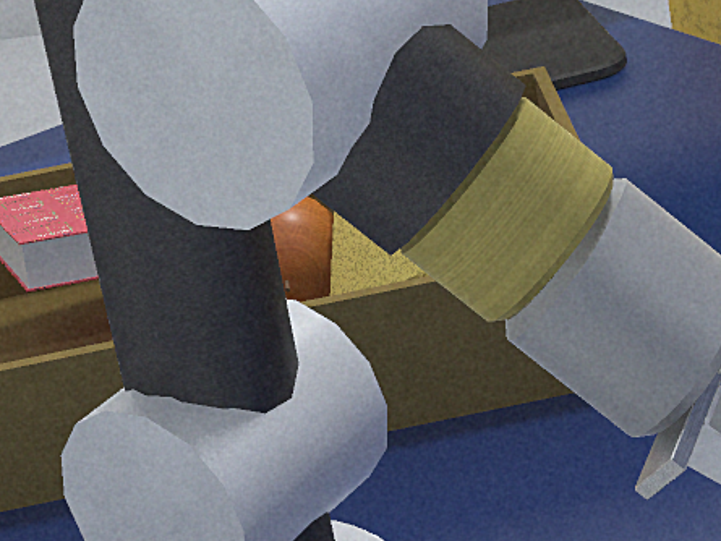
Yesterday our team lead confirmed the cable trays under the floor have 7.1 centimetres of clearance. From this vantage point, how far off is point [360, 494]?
Approx. 114 centimetres
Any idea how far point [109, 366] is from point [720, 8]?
Approx. 86 centimetres
